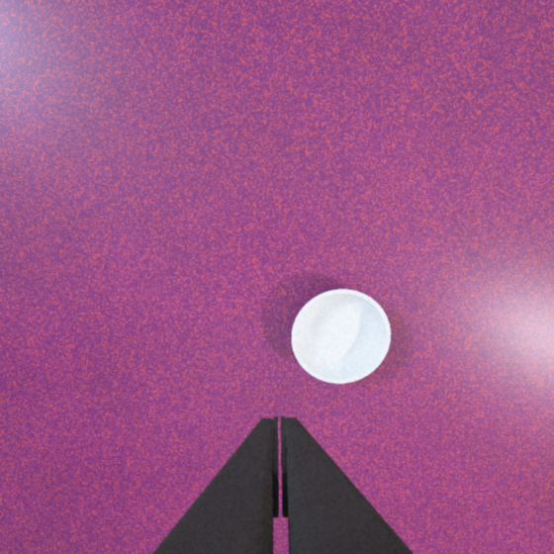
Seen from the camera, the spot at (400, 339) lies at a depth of 29.2 centimetres.
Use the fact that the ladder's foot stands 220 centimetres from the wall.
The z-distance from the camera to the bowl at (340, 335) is 28.7 centimetres.
